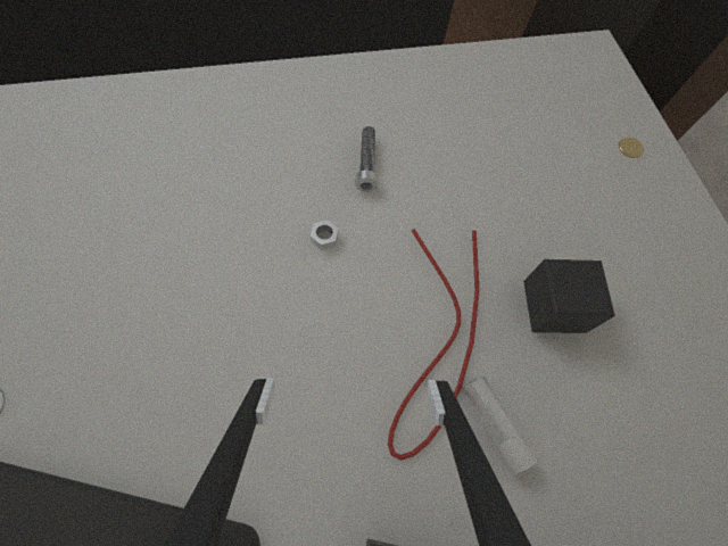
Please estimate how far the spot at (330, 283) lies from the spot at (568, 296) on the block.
Roughly 13.7 cm.
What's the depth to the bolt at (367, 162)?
Roughly 30.9 cm.
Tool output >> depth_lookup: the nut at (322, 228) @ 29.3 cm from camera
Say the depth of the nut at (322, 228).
29.3 cm.
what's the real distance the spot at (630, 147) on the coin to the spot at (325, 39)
Roughly 56.1 cm.
